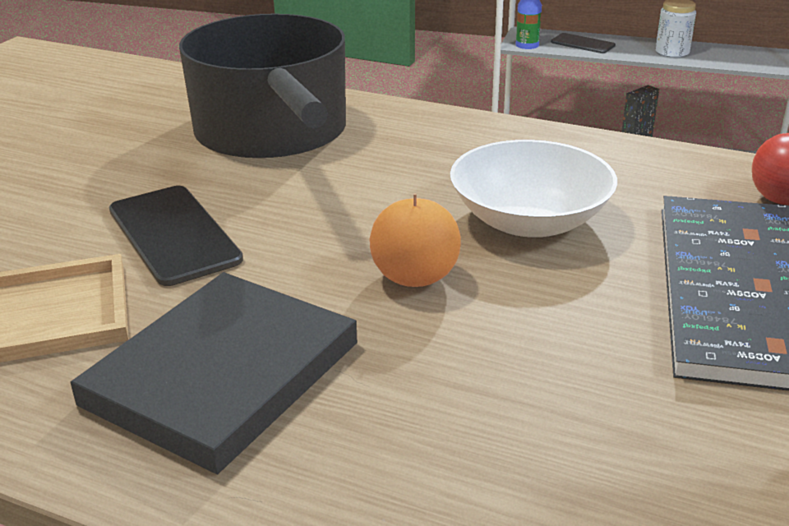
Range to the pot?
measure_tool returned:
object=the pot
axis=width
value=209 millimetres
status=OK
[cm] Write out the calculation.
True size = 20.9 cm, as given
Endpoints: (185, 87), (345, 84)
Size in the image = sqrt((345 - 185)^2 + (87 - 84)^2) = 160 px
Focal length: about 940 px
Distance = focal length * true size / size in the image = 940 * 20.9 / 160 = 122.8 cm
